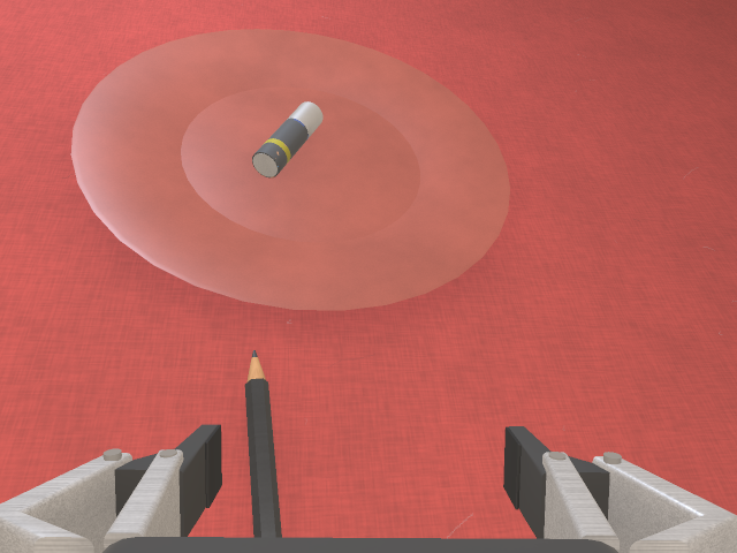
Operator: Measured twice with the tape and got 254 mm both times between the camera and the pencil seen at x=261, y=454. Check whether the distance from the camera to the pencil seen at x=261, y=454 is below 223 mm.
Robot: No
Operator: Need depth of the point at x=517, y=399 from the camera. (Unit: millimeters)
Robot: 314 mm
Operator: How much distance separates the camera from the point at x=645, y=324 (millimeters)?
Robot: 373 mm
